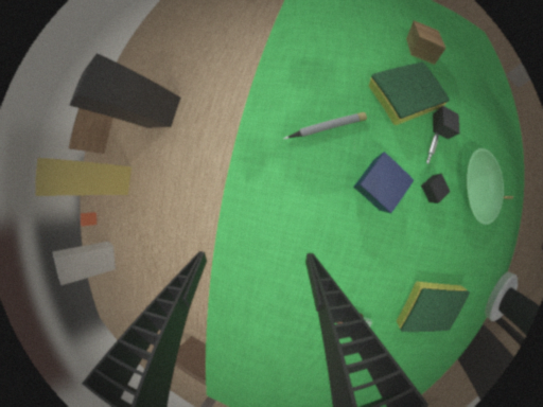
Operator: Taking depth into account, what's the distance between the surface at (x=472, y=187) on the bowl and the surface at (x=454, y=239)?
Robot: 2.8 inches.
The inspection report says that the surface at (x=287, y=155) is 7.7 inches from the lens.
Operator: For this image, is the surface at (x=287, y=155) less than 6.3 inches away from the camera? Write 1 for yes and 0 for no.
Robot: 0
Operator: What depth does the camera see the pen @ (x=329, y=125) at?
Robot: 6.8 inches.
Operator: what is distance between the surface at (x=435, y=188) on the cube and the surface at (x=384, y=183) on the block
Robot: 2.8 inches.
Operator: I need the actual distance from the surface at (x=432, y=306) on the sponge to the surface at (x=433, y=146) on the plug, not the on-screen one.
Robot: 7.4 inches.
